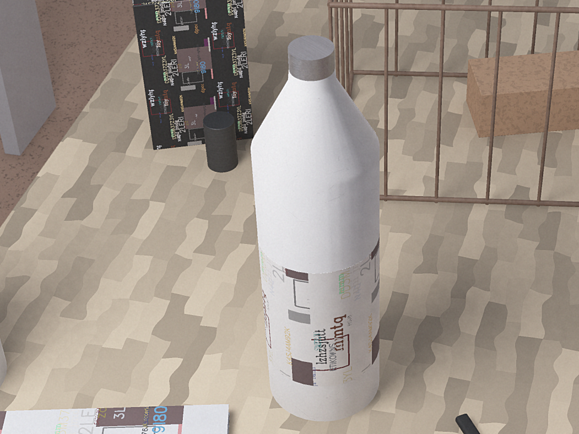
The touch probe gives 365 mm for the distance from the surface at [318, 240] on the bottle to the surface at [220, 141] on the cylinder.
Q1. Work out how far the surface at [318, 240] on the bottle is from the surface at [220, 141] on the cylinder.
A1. 365 mm.

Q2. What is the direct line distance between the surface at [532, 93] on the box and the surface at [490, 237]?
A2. 174 mm.

